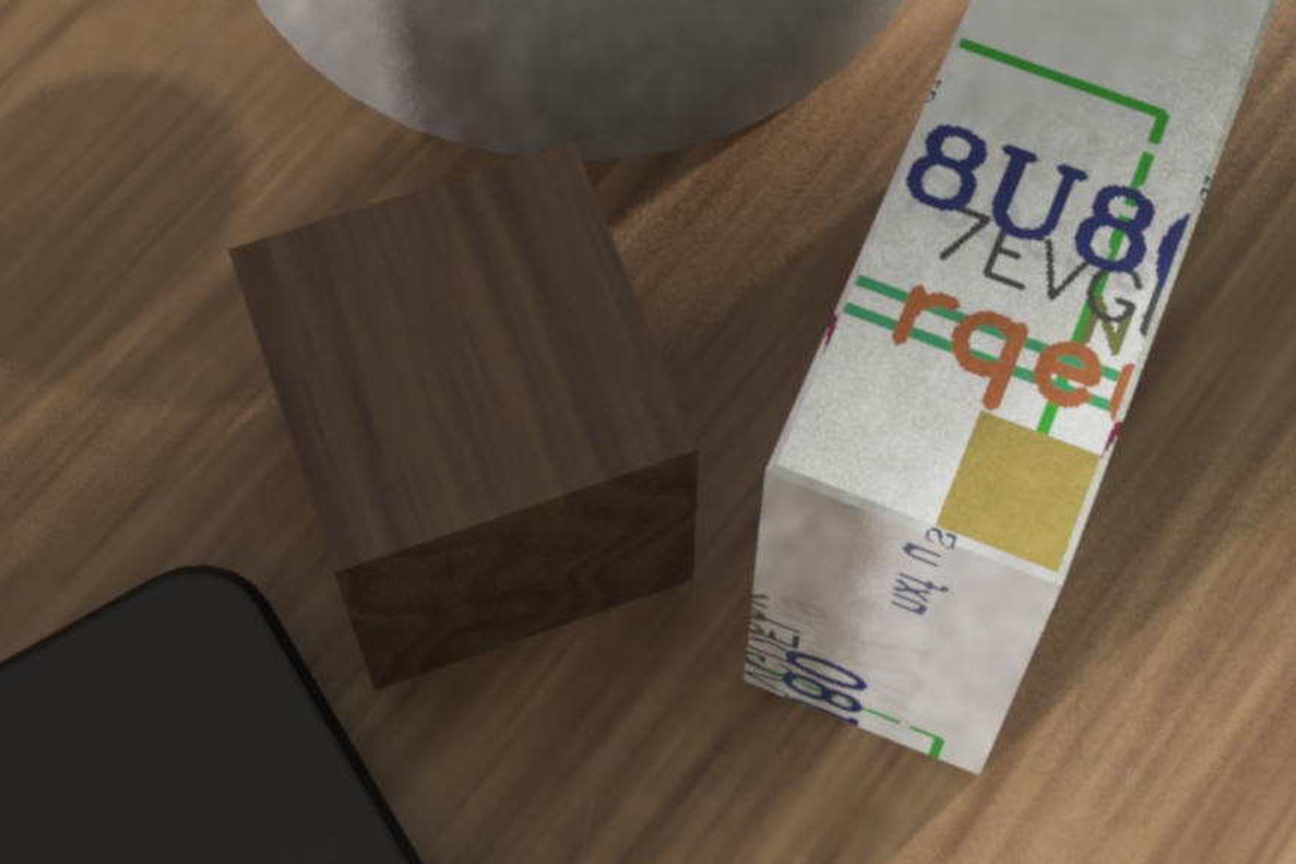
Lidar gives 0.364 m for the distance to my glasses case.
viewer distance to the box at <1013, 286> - 0.239 m
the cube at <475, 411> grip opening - 0.04 m
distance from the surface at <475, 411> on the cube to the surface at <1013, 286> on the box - 0.06 m
